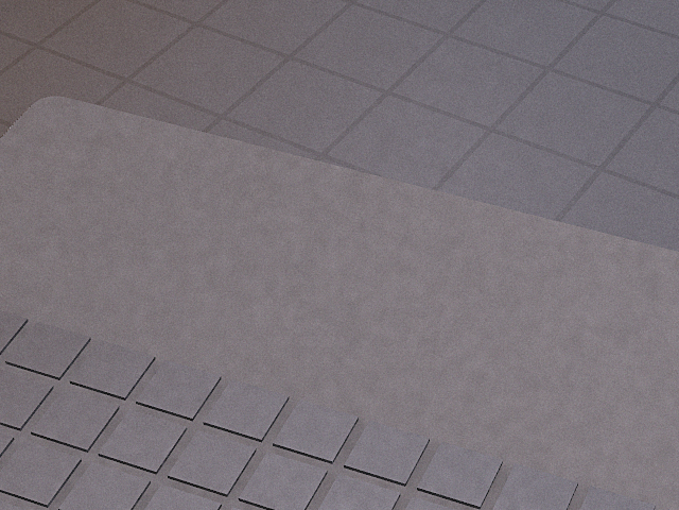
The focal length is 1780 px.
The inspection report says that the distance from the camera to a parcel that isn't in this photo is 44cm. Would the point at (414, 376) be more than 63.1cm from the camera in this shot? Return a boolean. false
